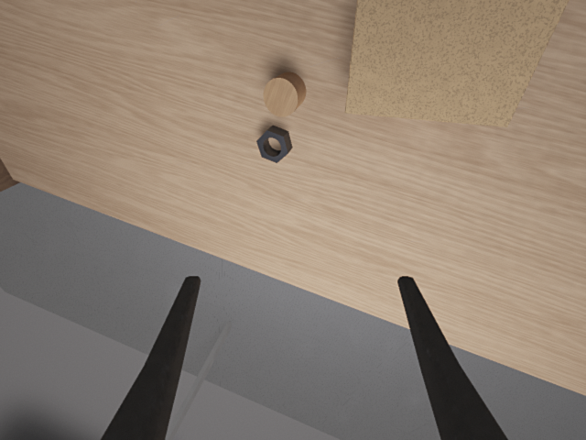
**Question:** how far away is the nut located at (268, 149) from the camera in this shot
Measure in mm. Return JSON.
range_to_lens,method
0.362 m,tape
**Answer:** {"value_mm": 362}

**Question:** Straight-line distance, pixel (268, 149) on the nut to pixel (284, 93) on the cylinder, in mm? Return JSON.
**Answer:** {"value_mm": 87}

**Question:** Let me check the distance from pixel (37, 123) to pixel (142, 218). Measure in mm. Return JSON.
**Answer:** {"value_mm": 237}

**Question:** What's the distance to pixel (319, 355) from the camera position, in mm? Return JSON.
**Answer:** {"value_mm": 3022}

